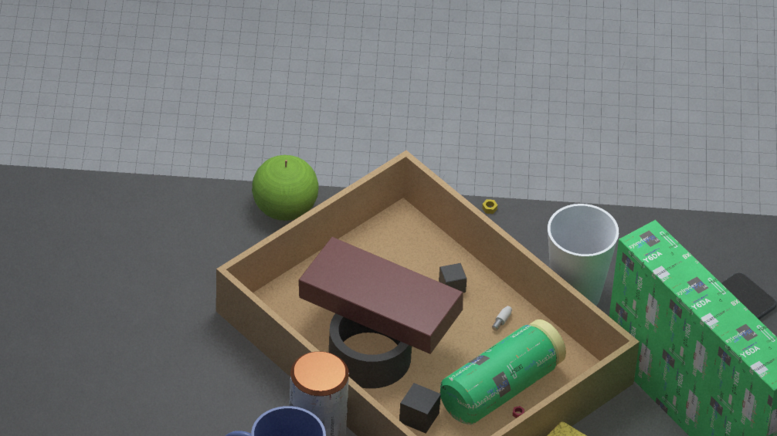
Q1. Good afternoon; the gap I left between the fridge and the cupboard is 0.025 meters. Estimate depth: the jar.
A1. 4.51 meters

